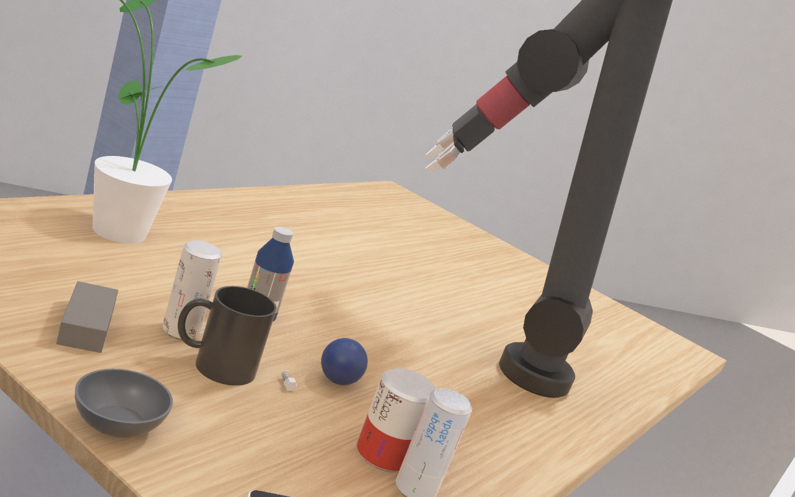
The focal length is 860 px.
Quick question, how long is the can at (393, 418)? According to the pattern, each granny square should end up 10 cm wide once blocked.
13 cm.
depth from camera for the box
110 cm.
